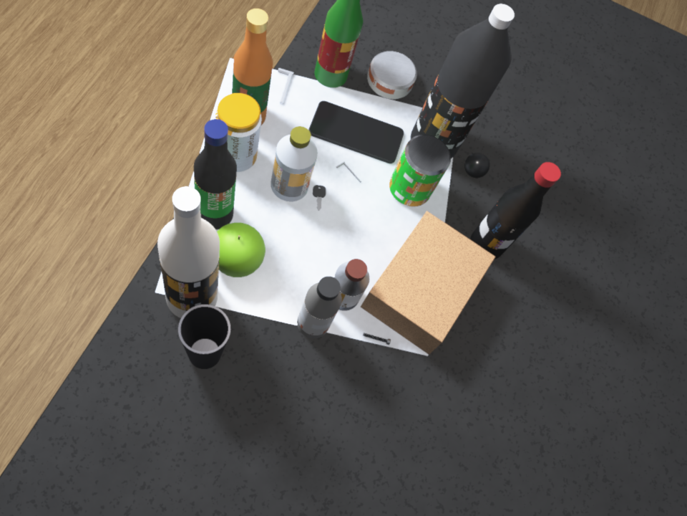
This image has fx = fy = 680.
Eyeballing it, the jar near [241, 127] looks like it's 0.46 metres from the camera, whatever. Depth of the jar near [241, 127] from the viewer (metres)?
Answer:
About 0.999 metres
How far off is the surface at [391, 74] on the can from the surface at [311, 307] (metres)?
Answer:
About 0.497 metres
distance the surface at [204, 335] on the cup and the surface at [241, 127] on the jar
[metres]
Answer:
About 0.306 metres
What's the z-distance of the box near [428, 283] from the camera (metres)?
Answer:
About 1.018 metres
